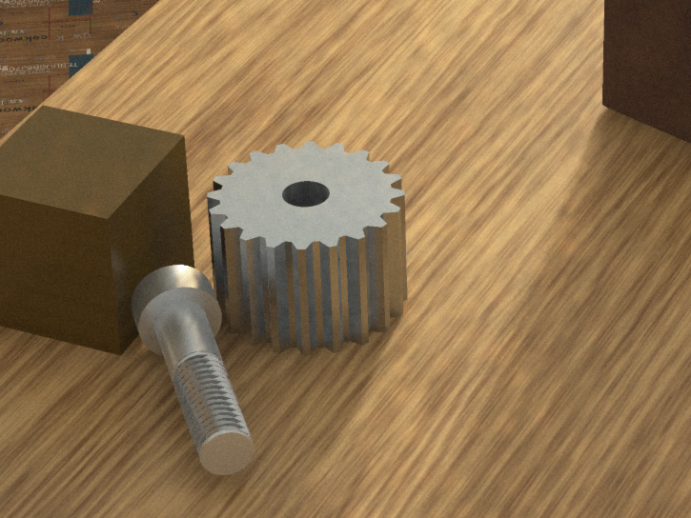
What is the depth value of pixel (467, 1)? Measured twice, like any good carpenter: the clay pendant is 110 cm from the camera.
About 61.7 cm from the camera.
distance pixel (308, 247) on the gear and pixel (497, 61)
I get 11.3 cm.
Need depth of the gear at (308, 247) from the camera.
Roughly 49.6 cm from the viewpoint.
